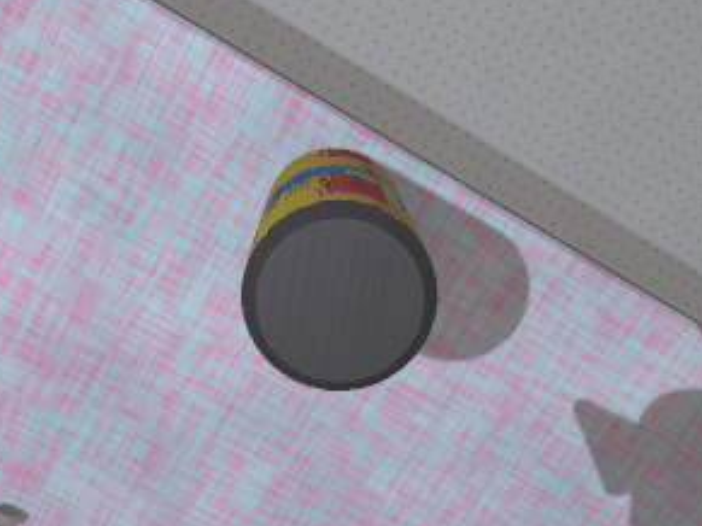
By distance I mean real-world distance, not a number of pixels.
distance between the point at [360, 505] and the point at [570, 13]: 0.953m
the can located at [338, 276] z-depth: 0.262m
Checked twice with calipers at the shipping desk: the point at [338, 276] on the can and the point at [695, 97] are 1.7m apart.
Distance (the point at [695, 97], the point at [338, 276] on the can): 1.7m
